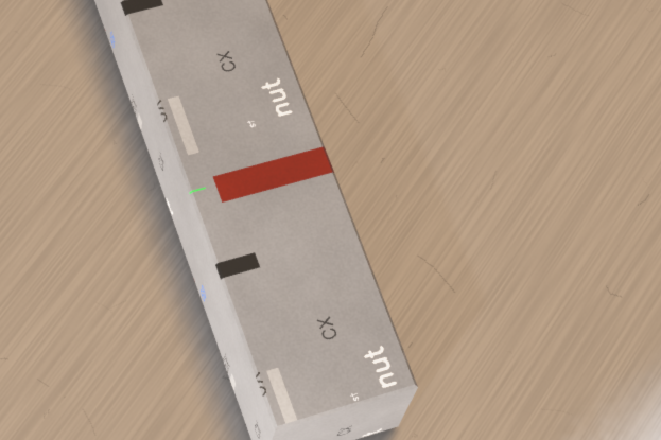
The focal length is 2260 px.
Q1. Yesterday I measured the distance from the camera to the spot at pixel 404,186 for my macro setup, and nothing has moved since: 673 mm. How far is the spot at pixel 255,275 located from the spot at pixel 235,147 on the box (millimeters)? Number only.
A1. 39

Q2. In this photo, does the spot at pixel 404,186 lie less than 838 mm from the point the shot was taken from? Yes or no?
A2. Yes.

